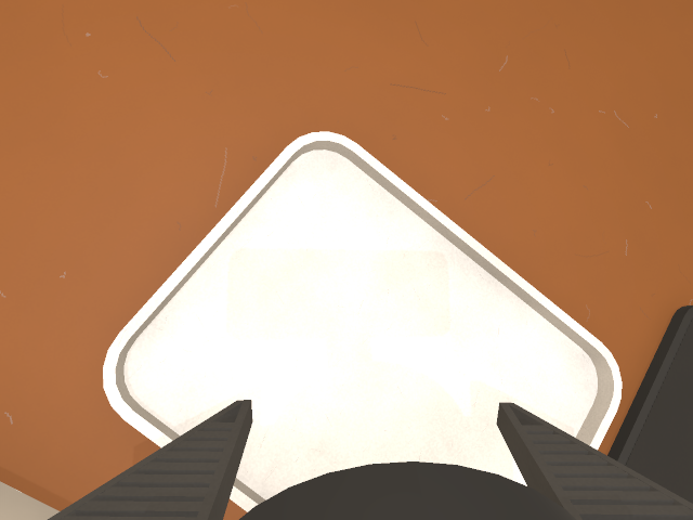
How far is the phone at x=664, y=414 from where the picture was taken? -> 156 mm
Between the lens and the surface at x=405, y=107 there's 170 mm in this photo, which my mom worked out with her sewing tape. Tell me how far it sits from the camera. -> 170 mm
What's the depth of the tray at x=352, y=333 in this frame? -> 147 mm
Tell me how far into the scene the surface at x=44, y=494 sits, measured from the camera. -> 125 mm
